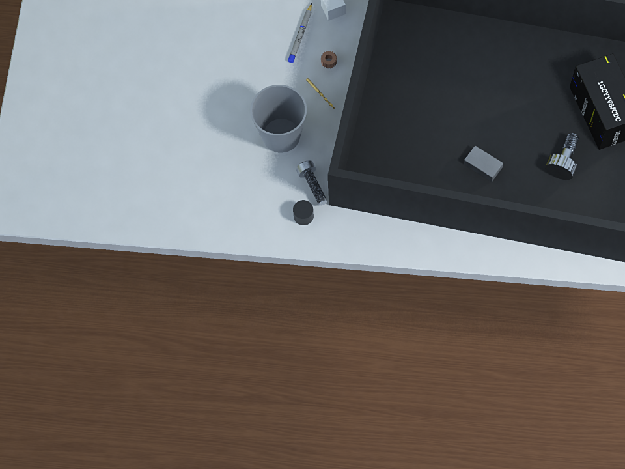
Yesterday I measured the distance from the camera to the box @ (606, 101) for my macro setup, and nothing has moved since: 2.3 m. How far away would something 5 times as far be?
11.5 m
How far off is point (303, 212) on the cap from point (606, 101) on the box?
0.5 m
